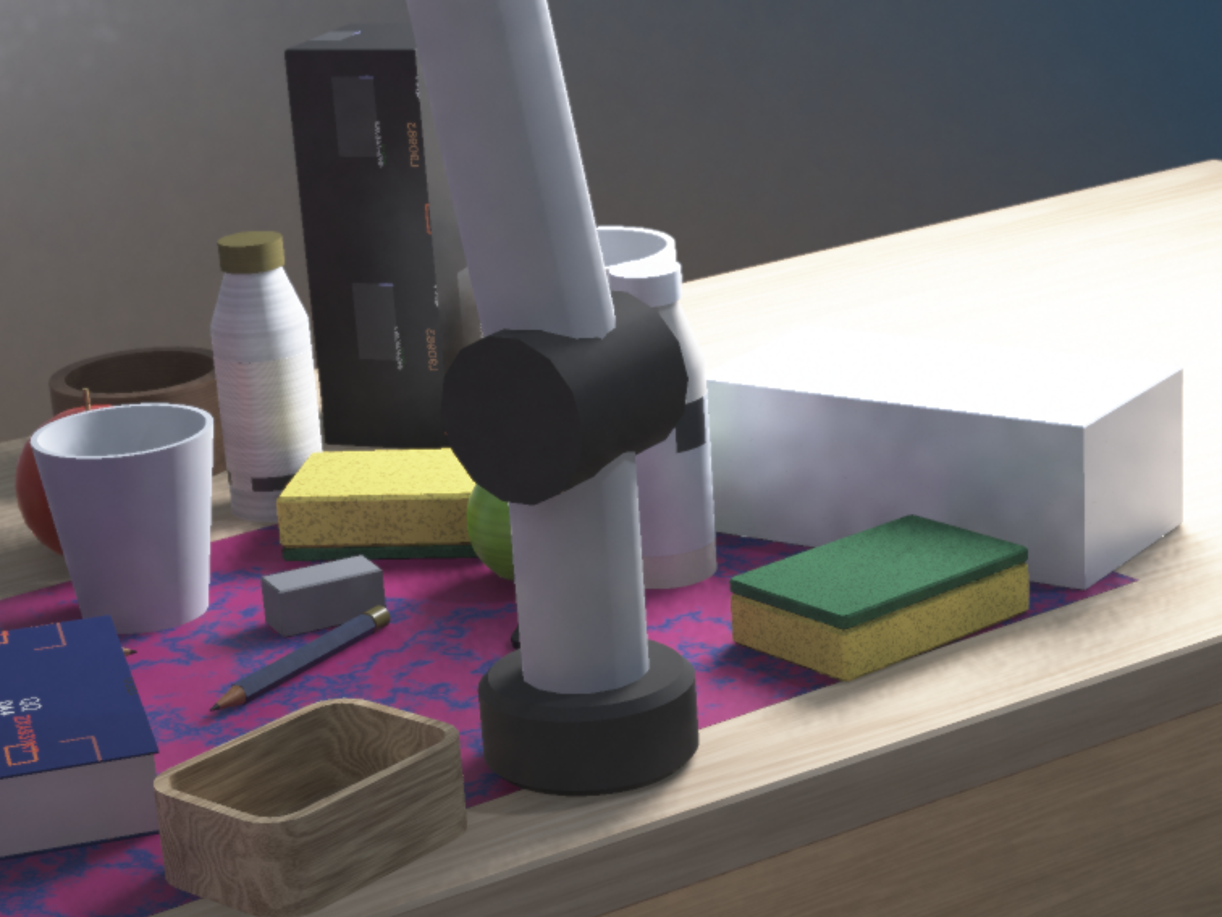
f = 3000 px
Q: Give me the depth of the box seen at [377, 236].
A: About 1.472 meters
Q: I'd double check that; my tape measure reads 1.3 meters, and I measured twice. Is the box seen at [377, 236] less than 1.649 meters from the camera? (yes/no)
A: Yes
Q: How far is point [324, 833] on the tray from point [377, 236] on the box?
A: About 0.47 meters
